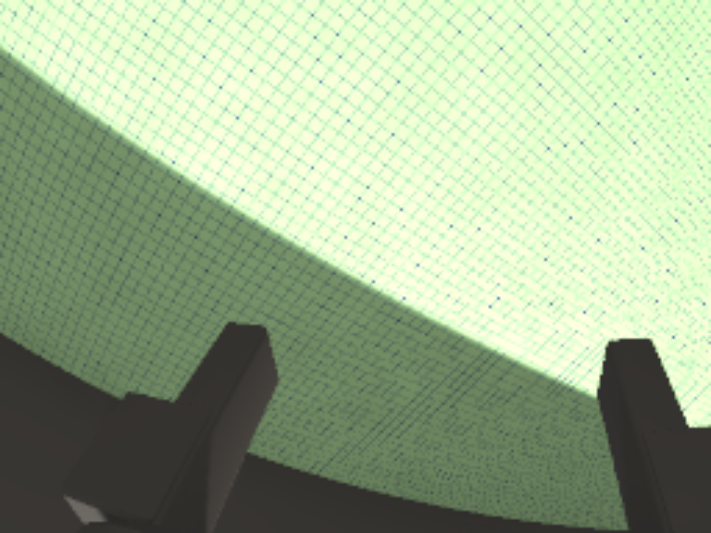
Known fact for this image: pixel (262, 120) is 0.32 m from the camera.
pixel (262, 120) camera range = 0.32 m
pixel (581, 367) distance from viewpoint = 0.48 m
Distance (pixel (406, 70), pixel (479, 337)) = 0.24 m
